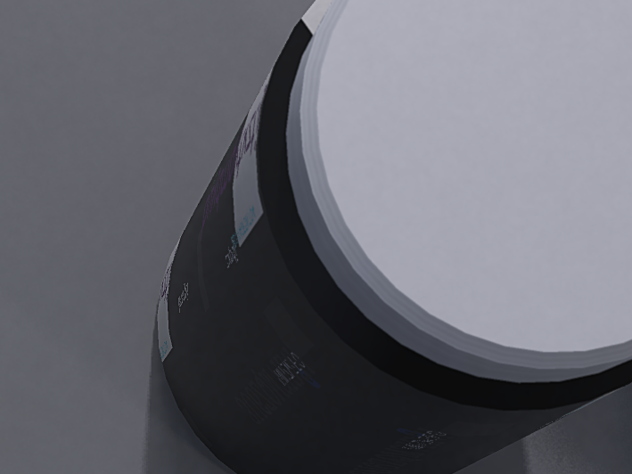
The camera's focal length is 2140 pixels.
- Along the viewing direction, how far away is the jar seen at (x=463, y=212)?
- 296 mm
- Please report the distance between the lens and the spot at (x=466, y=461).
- 377 mm
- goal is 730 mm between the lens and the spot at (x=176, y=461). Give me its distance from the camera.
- 435 mm
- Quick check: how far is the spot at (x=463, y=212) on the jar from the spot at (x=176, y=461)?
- 155 mm
